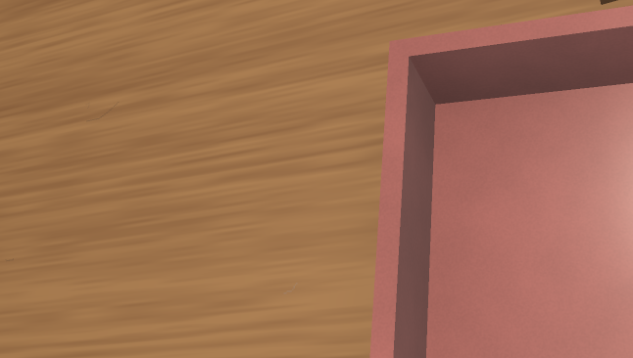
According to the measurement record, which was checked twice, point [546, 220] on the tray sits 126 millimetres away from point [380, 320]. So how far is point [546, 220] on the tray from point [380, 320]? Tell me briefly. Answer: Straight-line distance, point [546, 220] on the tray to point [380, 320]: 126 millimetres.
